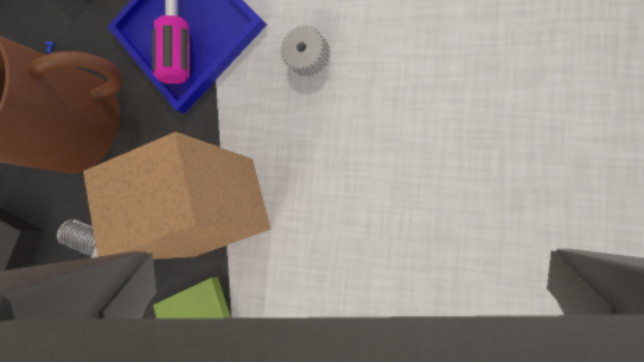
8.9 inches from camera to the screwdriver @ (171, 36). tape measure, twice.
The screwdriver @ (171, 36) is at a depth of 8.9 inches.
